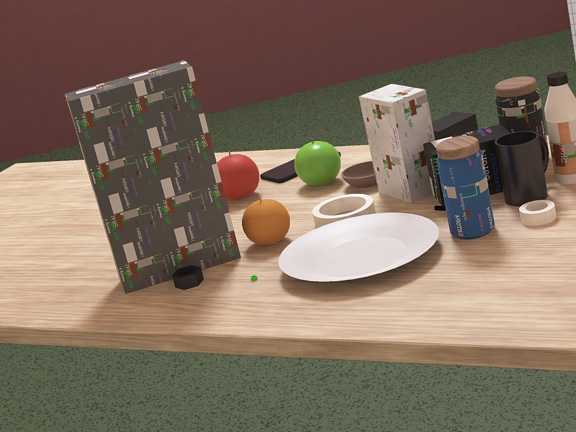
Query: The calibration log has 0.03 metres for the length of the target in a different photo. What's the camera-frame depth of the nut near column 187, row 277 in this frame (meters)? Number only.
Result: 1.78
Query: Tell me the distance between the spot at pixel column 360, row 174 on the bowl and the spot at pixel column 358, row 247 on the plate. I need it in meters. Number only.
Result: 0.31
